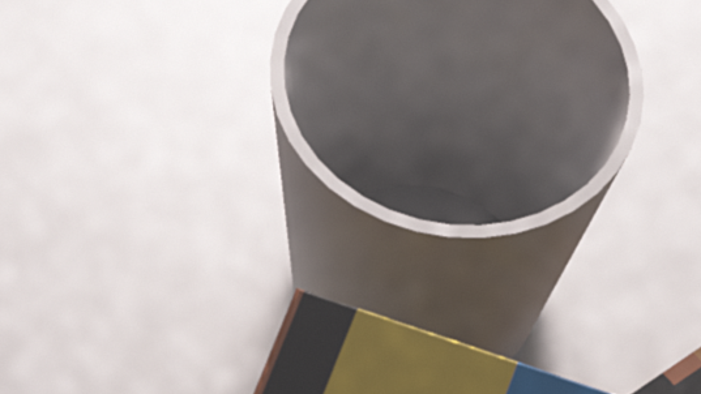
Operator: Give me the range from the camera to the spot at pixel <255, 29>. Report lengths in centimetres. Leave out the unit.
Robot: 115
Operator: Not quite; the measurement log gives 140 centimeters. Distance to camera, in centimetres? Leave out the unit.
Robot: 140
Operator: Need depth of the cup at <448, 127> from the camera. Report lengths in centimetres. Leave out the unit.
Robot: 135
